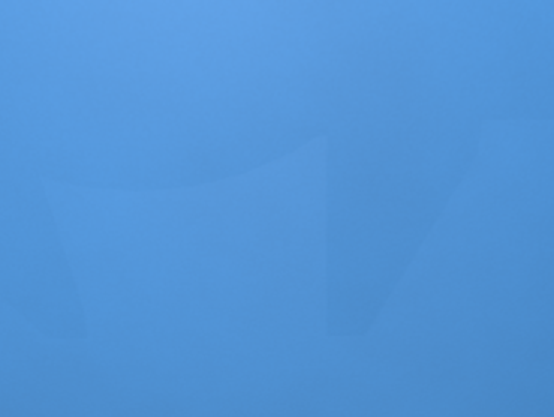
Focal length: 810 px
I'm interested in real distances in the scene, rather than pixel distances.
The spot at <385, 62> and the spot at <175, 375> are 75 millimeters apart.
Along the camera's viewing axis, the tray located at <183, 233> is 152 millimeters out.
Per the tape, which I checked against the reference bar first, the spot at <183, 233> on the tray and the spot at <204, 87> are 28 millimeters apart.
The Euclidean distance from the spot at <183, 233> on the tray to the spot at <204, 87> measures 28 millimeters.
